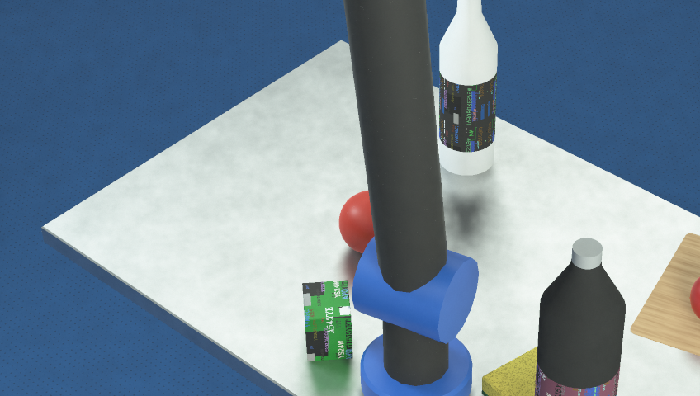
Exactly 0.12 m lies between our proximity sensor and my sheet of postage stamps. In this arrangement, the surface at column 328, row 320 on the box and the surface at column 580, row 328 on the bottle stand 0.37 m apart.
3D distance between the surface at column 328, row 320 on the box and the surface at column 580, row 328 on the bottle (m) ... 0.37
